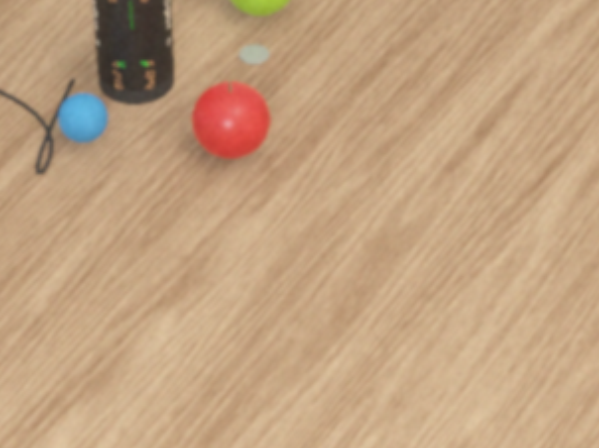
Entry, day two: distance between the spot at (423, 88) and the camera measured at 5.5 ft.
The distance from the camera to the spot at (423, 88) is 5.5 ft.
